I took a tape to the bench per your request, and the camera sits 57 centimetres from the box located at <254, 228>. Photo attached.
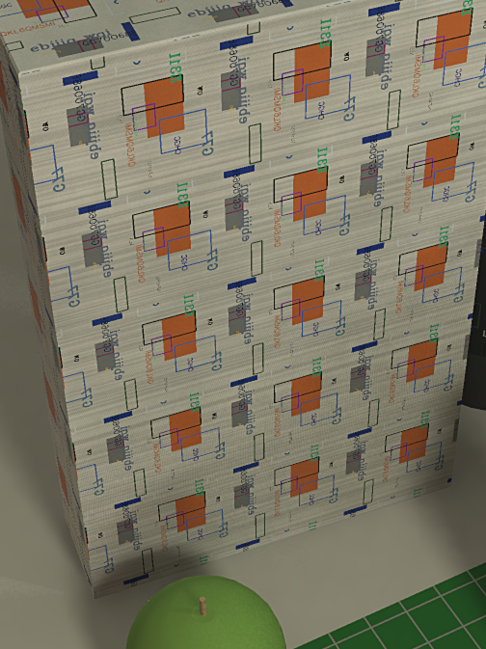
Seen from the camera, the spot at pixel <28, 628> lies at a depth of 68 centimetres.
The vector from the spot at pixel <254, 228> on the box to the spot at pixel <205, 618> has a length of 16.6 centimetres.
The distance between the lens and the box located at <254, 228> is 57 centimetres.
